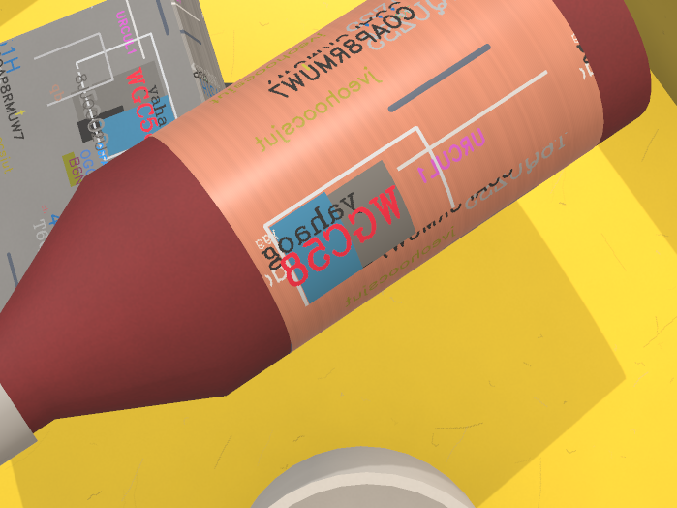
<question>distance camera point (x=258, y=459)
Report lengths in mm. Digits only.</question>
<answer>499</answer>
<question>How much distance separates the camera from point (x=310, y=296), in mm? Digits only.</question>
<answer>362</answer>
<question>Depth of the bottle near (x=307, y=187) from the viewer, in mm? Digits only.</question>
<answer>355</answer>
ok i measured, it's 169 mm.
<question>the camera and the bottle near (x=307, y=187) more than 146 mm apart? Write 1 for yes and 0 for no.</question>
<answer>1</answer>
